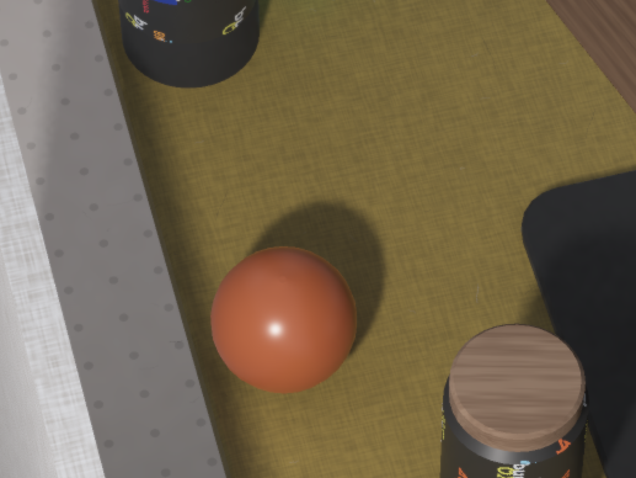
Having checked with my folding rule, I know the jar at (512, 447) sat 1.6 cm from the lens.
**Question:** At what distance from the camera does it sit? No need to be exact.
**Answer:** About 1.6 meters, going by the photo. Is 1.6 cm a typo?

